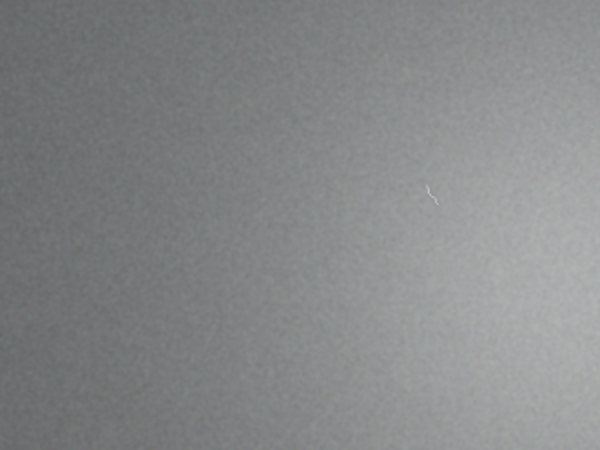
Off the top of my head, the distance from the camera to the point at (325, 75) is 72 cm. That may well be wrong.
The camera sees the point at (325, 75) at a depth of 34 cm.
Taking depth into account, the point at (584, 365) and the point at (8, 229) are 22 cm apart.
